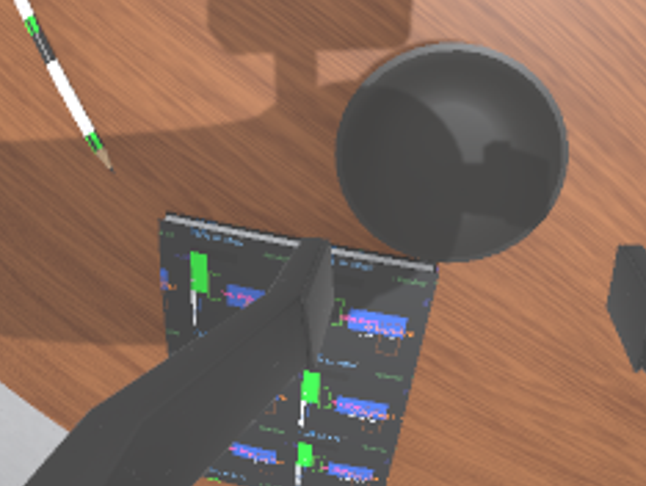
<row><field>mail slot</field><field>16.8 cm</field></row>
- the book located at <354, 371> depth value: 30.8 cm
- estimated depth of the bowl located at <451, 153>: 24.3 cm
